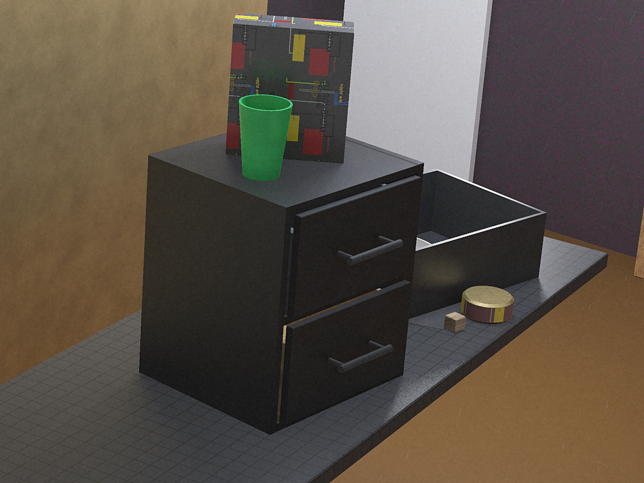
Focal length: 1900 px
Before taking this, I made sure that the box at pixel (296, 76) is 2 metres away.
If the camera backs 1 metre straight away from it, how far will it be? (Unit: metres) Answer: 3 metres
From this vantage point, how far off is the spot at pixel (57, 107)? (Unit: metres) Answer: 2.3 metres
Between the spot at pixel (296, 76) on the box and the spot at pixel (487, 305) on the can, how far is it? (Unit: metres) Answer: 0.4 metres
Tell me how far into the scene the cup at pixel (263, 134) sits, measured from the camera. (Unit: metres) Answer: 1.9 metres
